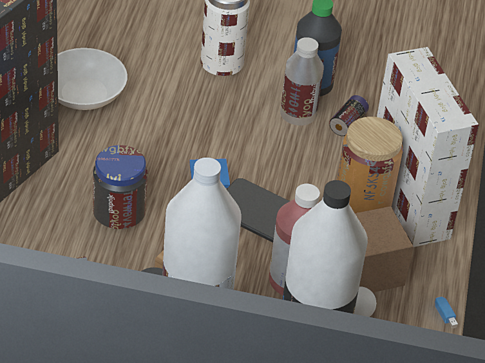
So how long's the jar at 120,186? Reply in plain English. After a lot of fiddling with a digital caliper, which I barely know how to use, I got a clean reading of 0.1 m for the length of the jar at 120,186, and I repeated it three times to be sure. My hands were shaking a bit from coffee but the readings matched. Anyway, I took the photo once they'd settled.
0.1 m.
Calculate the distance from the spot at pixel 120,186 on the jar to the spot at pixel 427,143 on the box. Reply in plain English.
0.4 m
